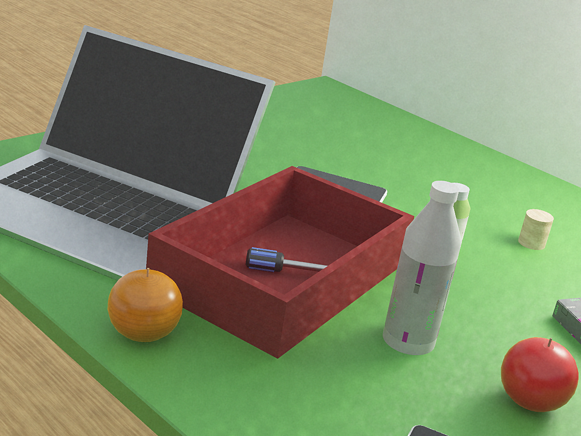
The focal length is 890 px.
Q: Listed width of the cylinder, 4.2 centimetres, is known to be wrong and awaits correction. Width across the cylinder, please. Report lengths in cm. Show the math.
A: Distance from the camera ≈ 130.3 cm
Endpoints: (522, 225), (548, 233)
Size in pixels = sqrt((548 - 522)^2 + (233 - 225)^2) = 27 px
Real size = distance from the camera * size in pixels / focal length = 130.3 * 27 / 890 = 4.0 cm
